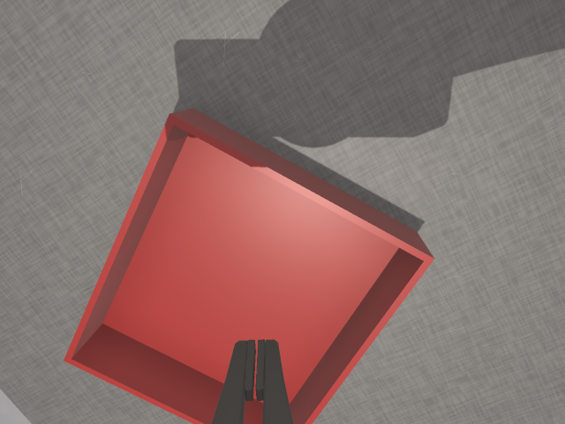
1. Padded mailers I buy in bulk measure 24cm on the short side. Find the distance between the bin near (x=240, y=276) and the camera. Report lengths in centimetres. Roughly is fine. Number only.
38
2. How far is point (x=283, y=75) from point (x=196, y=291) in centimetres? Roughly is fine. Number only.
21
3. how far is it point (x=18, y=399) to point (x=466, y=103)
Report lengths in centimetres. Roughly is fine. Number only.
54
